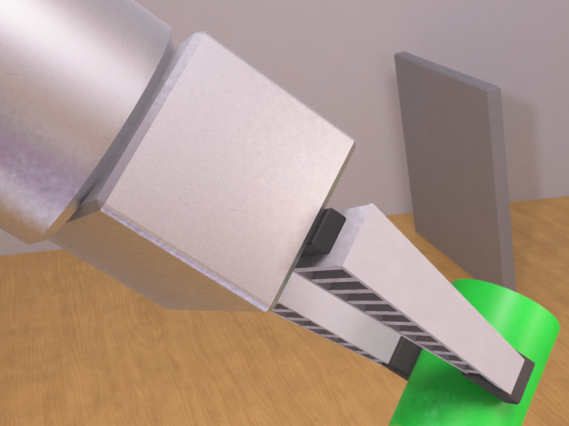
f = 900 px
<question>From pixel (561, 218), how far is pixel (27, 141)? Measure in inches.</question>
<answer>~90.1 inches</answer>
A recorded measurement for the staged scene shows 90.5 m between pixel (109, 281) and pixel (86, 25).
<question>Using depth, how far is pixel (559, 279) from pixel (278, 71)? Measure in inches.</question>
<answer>approx 36.5 inches</answer>
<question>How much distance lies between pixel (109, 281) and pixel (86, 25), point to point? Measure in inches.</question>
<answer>I think there's been a mix-up: it looks like 90.5 inches, not 90.5 m.</answer>
